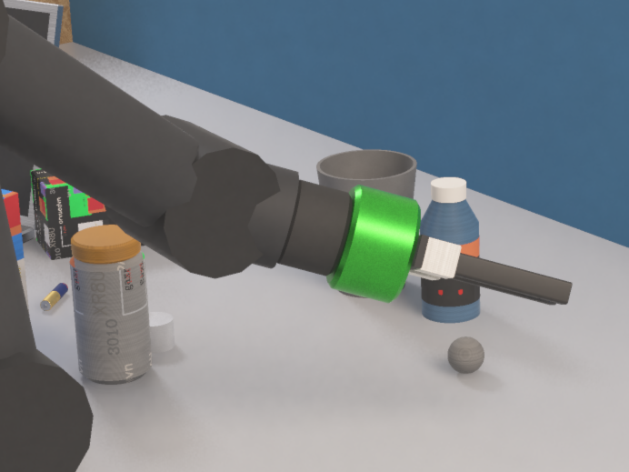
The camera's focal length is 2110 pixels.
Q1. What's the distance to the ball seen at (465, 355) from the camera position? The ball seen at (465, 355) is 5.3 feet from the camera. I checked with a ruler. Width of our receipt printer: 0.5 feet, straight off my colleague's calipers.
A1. 5.3 feet, as you mentioned.

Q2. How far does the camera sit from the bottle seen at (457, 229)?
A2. It's 5.6 feet away.

